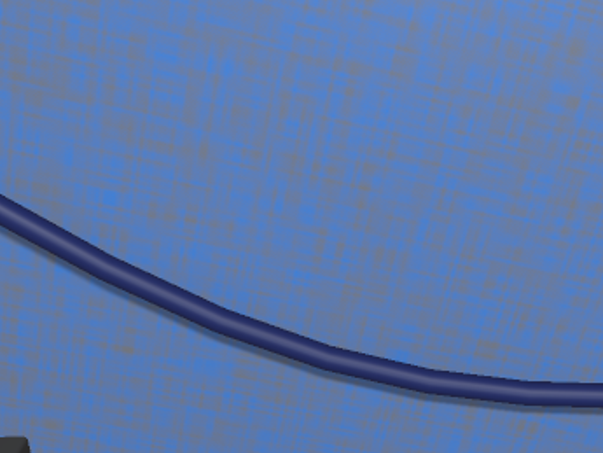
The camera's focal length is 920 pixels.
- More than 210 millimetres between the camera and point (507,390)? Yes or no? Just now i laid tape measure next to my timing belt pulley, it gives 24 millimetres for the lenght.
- no
